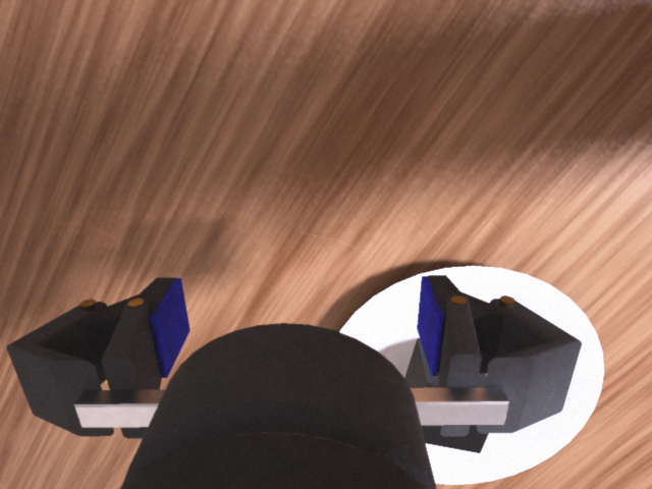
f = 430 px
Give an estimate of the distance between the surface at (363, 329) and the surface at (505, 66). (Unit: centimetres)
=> approx. 16.4 cm
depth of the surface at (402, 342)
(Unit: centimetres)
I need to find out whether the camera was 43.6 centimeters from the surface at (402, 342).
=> approx. 27.8 cm
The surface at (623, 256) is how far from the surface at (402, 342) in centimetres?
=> approx. 13.9 cm
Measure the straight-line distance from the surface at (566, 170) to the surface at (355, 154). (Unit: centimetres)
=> approx. 11.5 cm
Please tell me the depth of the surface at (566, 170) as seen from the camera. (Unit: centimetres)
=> approx. 23.3 cm
